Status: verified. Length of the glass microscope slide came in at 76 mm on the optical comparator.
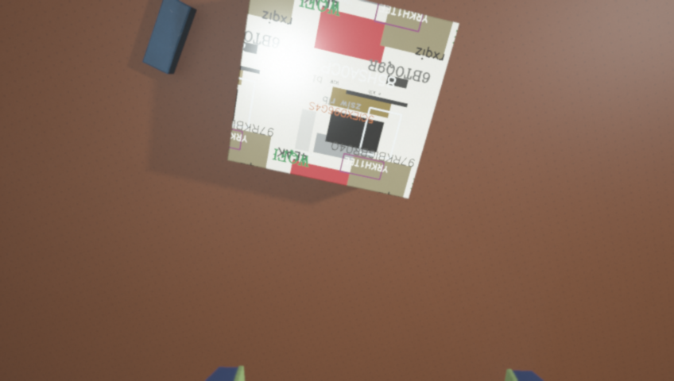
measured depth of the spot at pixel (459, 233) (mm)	405
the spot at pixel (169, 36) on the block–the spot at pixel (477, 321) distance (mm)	428
